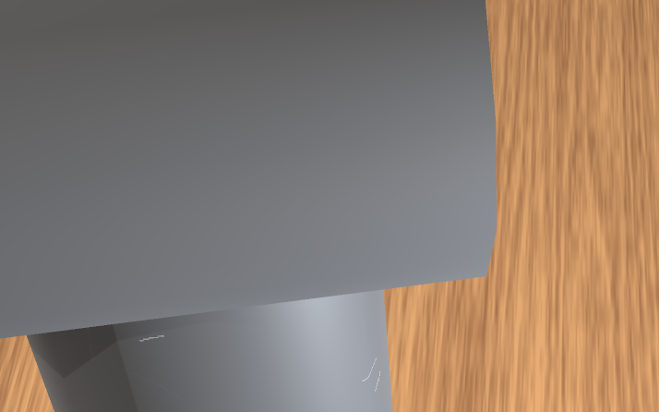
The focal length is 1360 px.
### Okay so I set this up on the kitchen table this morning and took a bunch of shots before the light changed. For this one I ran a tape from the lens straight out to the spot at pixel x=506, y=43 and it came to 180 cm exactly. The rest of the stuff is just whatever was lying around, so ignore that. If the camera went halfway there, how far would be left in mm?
That would be 900mm.

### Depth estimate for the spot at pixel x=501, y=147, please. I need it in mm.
Depth: 1701mm.

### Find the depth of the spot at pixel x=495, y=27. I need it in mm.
1818mm from the camera.

